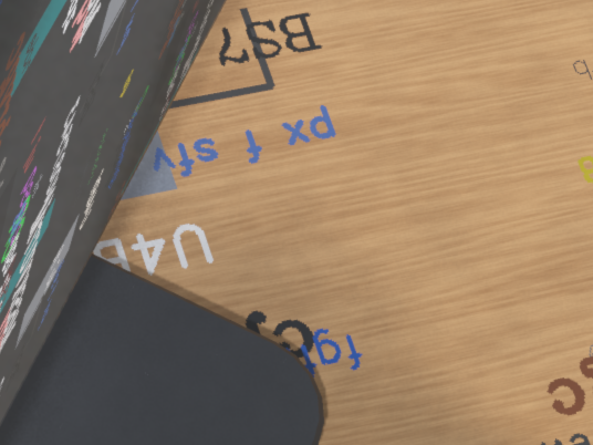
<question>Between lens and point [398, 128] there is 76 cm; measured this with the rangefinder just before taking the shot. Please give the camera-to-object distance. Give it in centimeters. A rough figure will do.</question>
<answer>76</answer>
